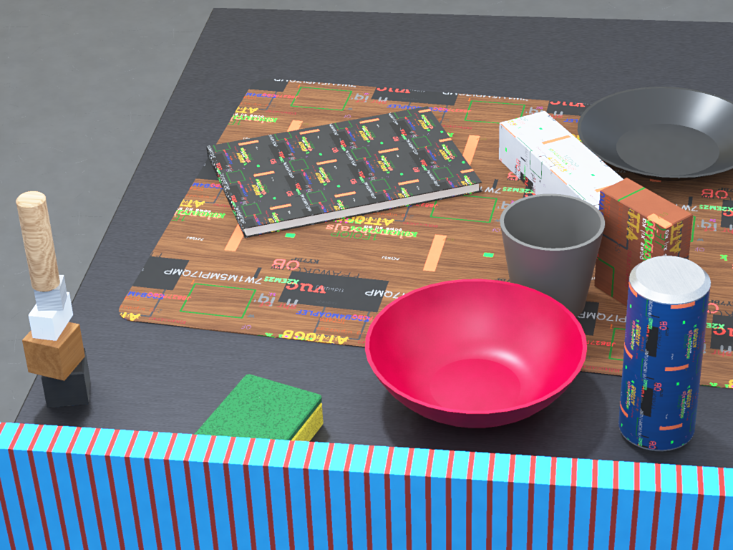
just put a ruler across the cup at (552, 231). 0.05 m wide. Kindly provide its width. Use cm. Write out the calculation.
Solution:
True size ≈ 5.0 cm (as stated)
So the width is 5.0 cm.
